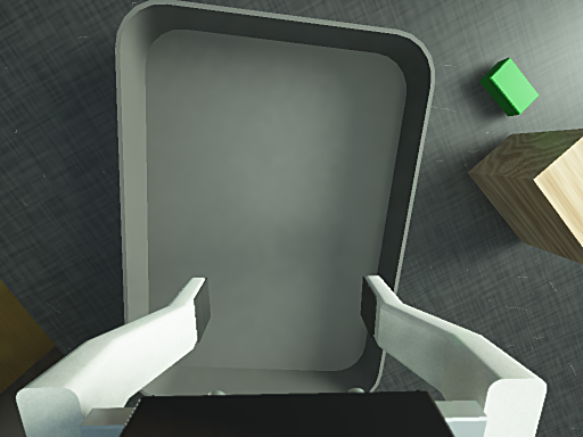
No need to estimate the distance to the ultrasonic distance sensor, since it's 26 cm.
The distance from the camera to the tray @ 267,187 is 26.2 cm.
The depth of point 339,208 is 27.1 cm.
